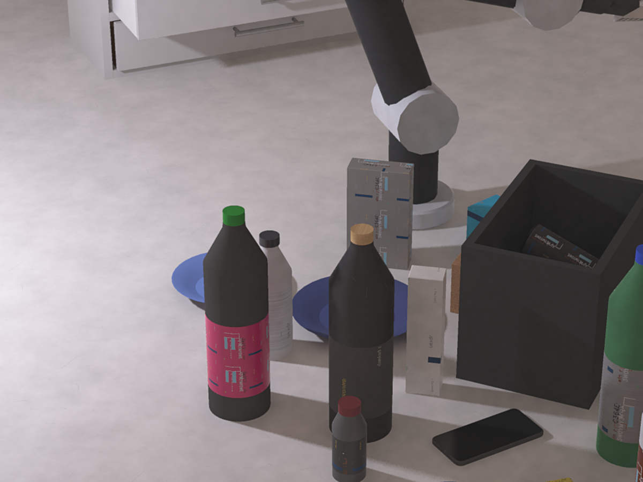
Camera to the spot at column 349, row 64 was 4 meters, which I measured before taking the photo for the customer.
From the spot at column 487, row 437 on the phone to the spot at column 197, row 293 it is 0.65 meters.
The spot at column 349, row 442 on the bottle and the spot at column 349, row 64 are 1.59 meters apart.
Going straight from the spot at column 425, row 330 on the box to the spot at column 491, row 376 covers 0.15 meters.
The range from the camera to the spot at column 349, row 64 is 4 meters.
